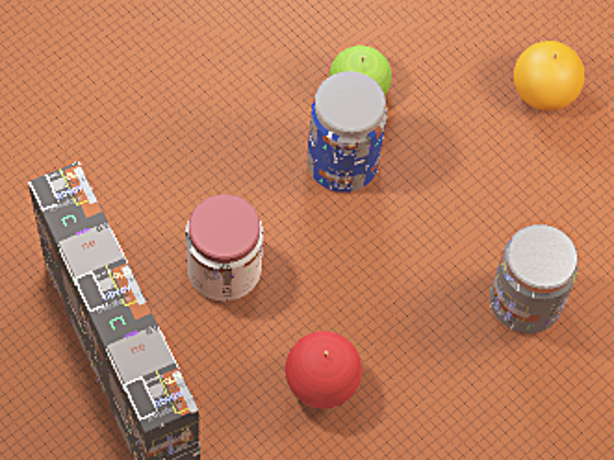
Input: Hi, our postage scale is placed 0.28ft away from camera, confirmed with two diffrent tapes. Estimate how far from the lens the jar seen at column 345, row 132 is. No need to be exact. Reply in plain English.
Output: The camera is 6ft from the jar seen at column 345, row 132.
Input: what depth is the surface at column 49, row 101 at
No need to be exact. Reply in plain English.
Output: Roughly 6ft from the viewpoint.
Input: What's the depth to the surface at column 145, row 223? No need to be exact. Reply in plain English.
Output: About 6ft from the camera.
